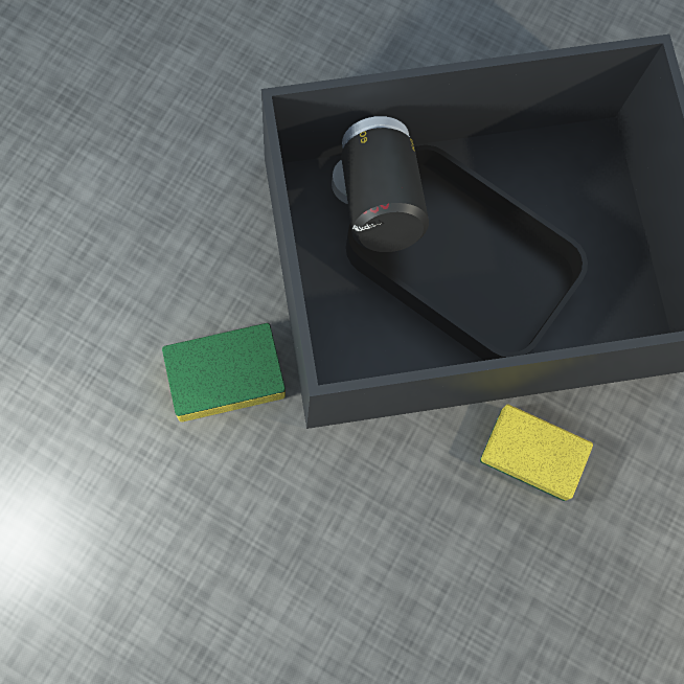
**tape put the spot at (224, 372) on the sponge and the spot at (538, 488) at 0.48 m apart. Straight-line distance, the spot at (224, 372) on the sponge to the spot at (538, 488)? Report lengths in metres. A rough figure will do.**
According to the information above, 0.48 m.

